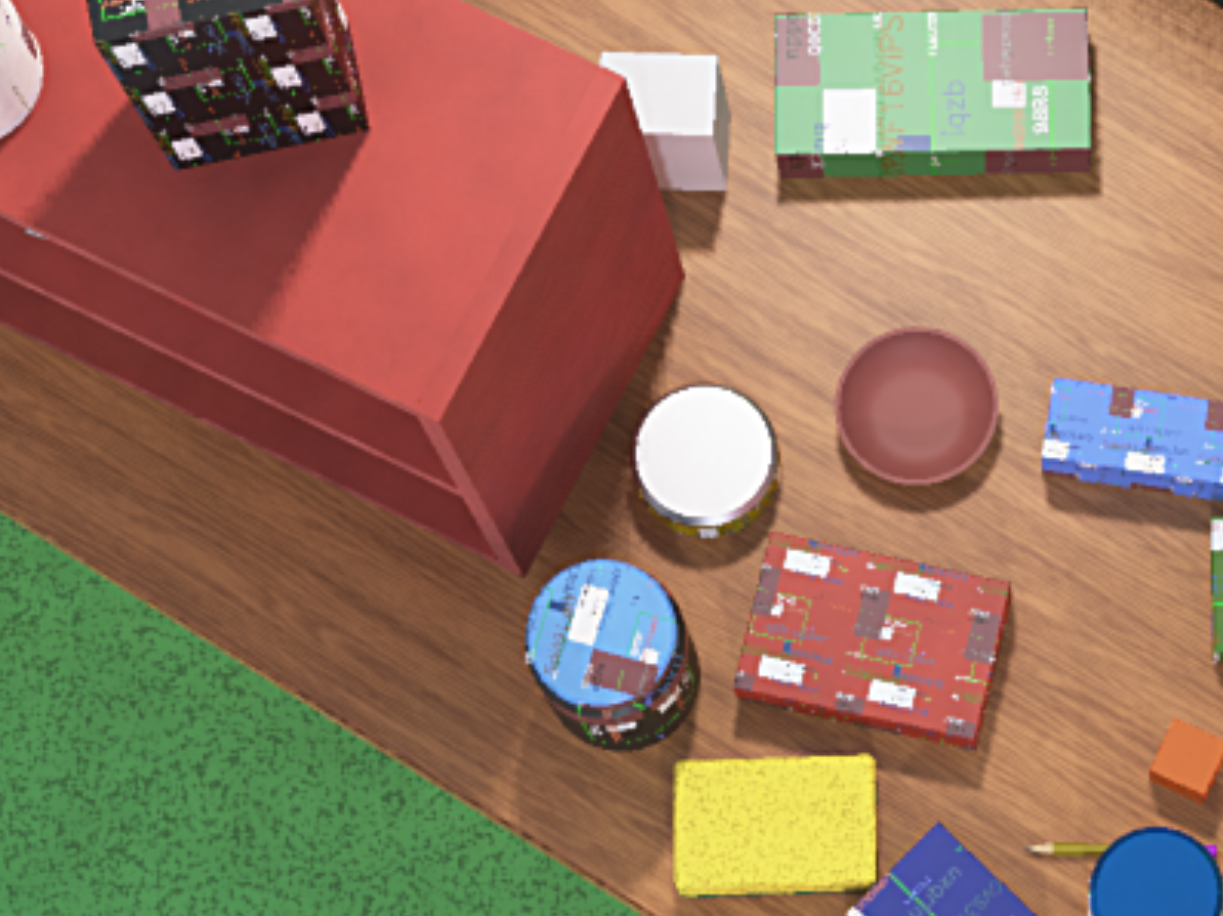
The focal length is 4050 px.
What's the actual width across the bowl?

Roughly 0.09 m.

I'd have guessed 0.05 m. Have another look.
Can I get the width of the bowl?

Roughly 0.09 m.

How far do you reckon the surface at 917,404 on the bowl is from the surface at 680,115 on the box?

Roughly 0.21 m.

